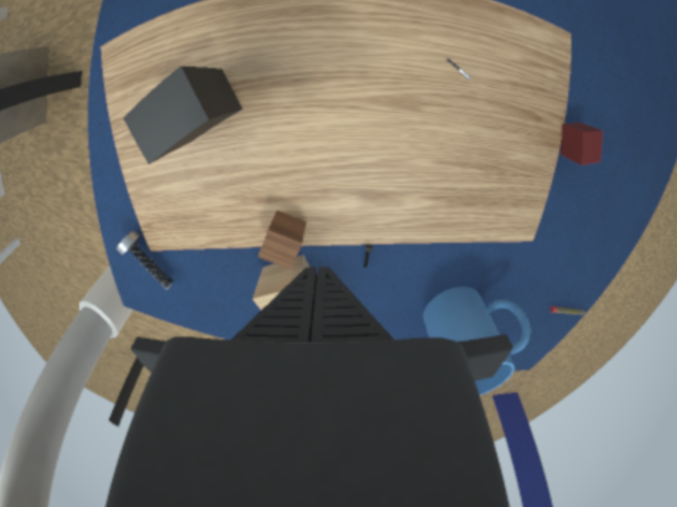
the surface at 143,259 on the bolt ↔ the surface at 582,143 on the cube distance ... 45 centimetres.
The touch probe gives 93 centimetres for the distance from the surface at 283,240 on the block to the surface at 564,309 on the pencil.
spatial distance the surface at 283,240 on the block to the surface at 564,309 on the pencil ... 93 centimetres.
